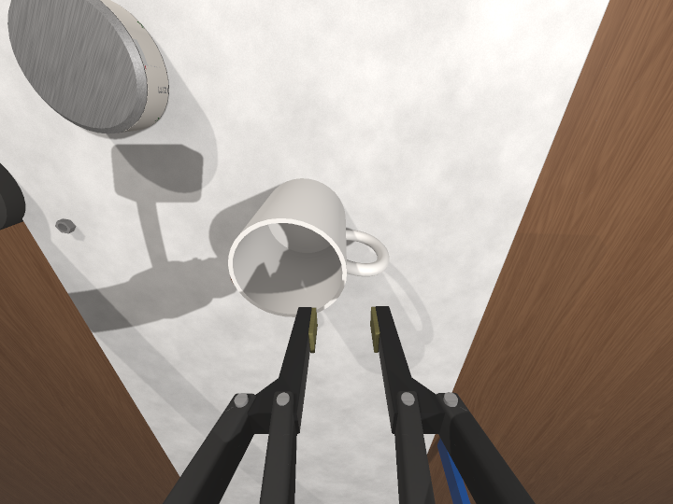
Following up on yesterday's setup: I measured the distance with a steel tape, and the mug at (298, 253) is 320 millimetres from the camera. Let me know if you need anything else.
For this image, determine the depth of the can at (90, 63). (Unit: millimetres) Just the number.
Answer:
202
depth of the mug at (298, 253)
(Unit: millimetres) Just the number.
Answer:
320
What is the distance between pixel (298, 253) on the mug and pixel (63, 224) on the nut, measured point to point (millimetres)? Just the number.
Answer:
283
